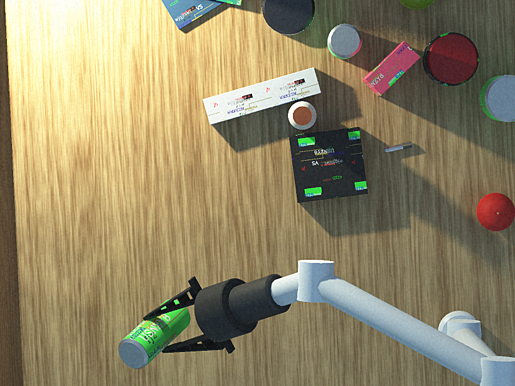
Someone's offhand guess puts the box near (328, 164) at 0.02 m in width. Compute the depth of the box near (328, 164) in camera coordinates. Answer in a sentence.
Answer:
Along the camera's viewing axis, the box near (328, 164) is 3.1 m out.
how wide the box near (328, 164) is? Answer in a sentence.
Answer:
Edge to edge, the box near (328, 164) spans 0.11 m.
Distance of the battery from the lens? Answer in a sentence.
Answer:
Seen from the camera, the battery lies at a depth of 3.12 m.
